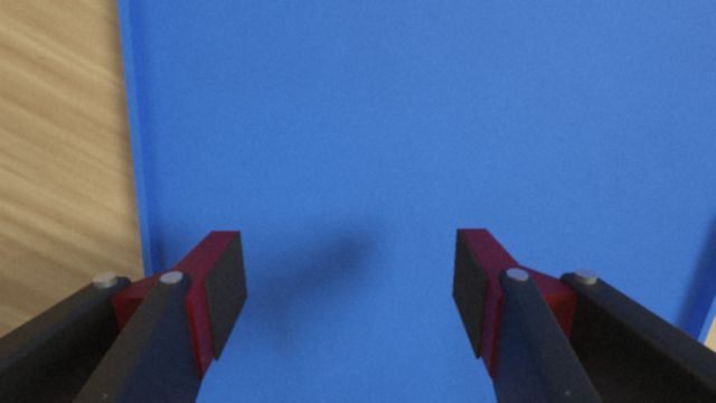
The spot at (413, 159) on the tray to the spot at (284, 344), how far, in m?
0.097
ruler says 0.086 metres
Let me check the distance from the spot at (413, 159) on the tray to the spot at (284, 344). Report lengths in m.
0.086
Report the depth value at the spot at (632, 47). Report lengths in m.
0.131
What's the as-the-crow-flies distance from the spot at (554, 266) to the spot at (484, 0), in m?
0.094
